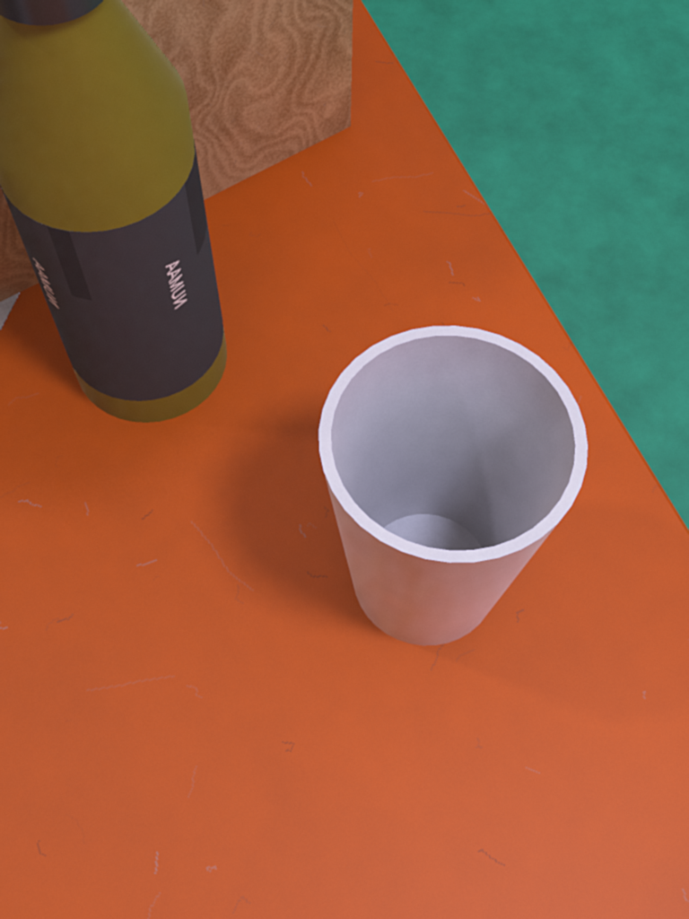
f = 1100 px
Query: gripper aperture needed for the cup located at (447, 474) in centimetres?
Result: 6.4 cm
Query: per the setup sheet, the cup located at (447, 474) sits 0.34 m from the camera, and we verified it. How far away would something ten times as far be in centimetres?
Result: 340 cm
